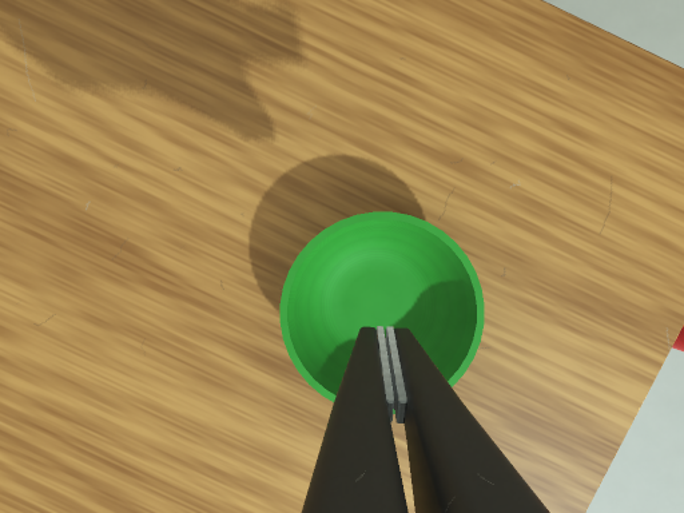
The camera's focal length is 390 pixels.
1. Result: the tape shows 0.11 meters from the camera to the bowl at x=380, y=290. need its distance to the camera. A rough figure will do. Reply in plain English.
0.11 meters.
